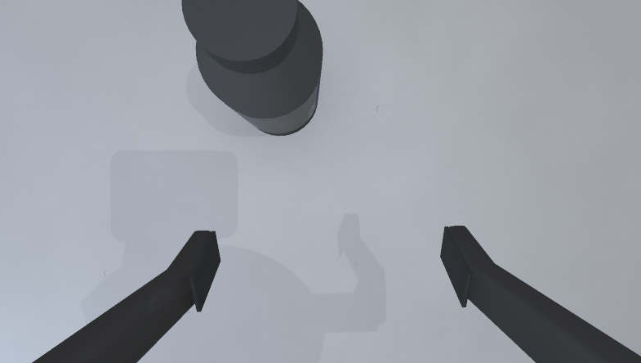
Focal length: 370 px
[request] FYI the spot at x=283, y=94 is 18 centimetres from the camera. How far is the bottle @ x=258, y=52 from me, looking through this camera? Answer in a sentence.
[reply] The camera is 13.7 centimetres from the bottle @ x=258, y=52.
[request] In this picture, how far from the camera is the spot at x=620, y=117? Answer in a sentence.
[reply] The camera is 32.1 centimetres from the spot at x=620, y=117.
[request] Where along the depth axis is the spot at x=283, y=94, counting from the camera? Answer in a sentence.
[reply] That's 18 centimetres.
